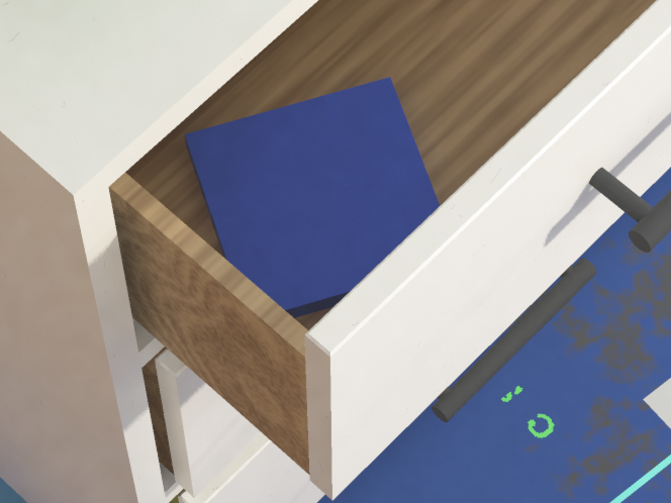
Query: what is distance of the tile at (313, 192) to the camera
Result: 39 inches.
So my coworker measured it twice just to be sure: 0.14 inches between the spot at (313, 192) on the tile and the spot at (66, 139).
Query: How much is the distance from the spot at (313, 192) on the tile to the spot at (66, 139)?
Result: 0.14 inches can't be right. It looks like about 7 inches.
